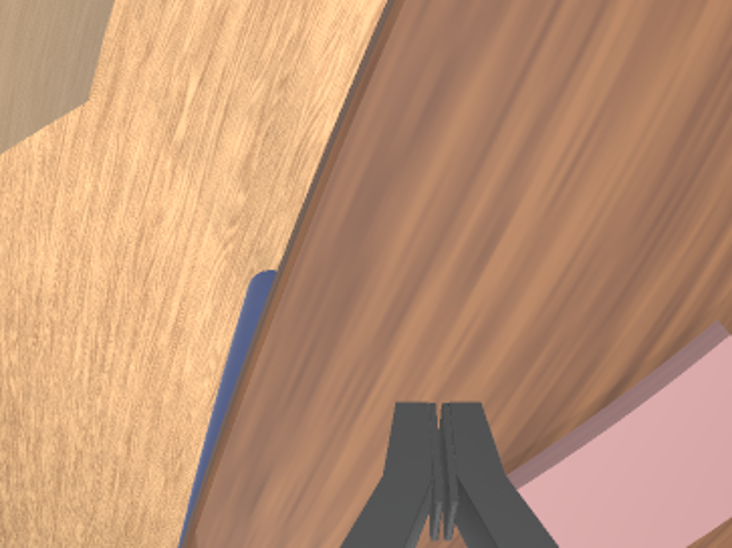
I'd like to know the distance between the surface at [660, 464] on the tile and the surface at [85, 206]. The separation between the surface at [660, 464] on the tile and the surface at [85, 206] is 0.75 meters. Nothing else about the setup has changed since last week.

It comes to 0.75 meters.

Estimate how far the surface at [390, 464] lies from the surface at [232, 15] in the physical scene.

It comes to 0.651 meters.

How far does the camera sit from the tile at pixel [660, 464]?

That's 0.146 meters.

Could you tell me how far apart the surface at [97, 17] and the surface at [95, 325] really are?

It comes to 0.447 meters.

